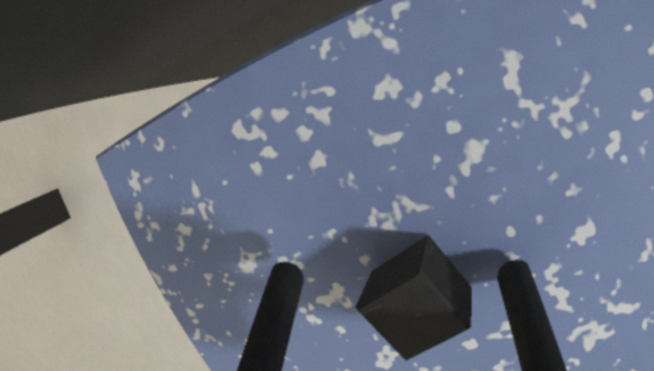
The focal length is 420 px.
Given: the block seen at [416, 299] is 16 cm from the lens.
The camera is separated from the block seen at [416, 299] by 16 cm.
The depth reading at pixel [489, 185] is 17 cm.
